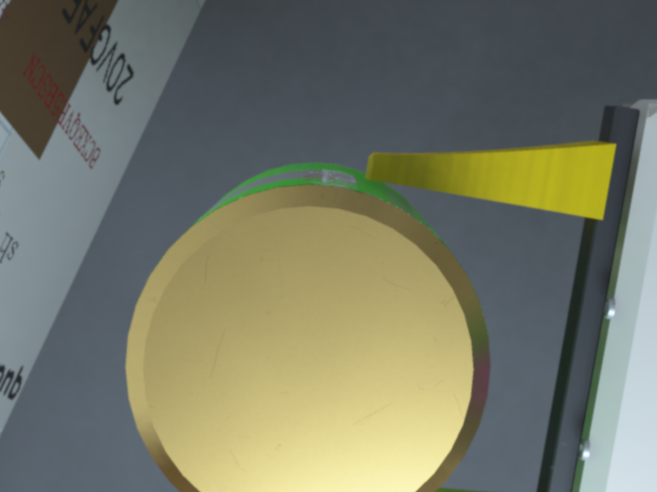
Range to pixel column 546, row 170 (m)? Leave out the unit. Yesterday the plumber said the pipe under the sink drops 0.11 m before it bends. 0.309
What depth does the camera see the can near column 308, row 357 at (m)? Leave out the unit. 0.268
